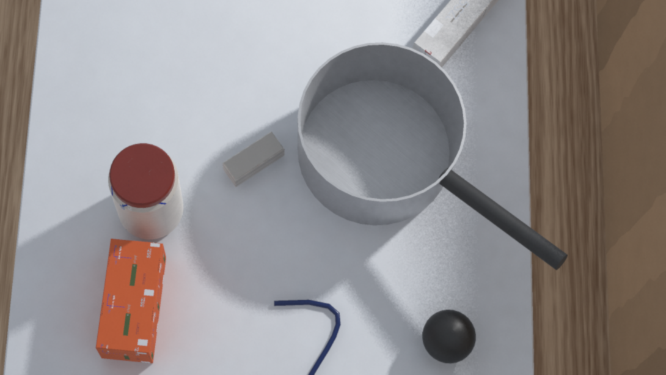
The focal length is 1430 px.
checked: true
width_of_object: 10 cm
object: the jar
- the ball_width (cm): 8
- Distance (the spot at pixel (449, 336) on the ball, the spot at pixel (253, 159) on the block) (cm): 41
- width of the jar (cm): 10
